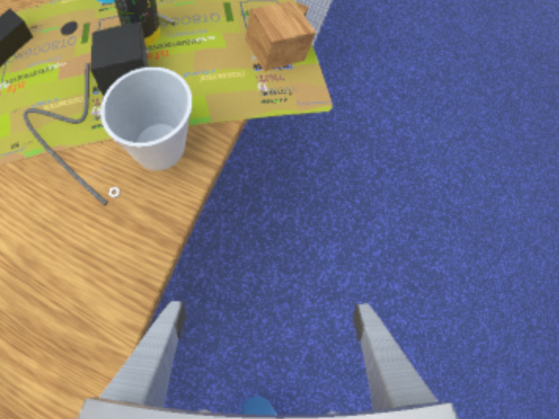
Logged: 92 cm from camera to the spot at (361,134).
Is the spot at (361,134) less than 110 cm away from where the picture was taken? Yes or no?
Yes

